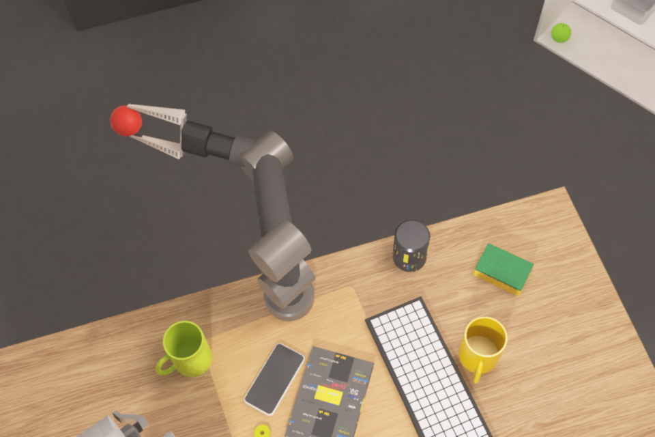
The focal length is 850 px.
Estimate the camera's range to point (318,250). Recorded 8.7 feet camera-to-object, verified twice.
8.7 feet.
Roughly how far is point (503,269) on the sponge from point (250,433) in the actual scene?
2 feet.
